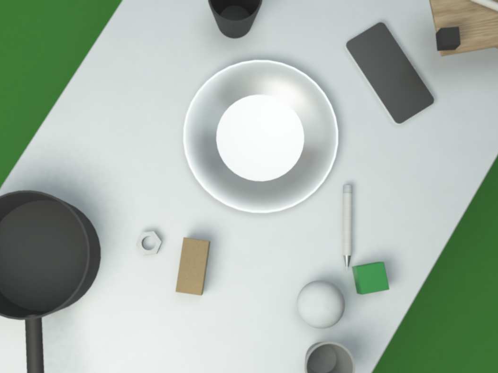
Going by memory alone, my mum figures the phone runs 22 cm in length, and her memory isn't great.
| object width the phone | 7 cm |
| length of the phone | 15 cm |
